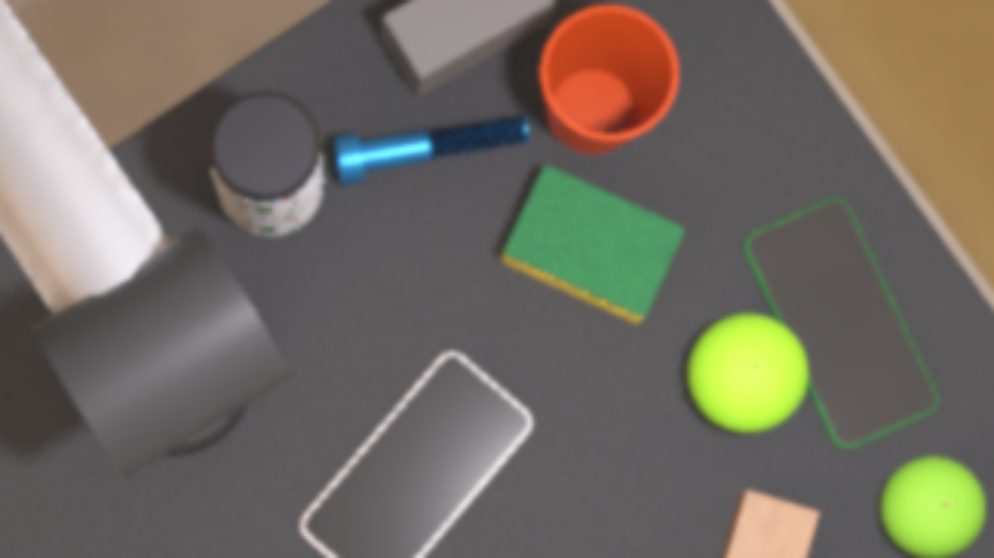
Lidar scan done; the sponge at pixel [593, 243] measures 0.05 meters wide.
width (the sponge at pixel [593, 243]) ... 0.05 meters
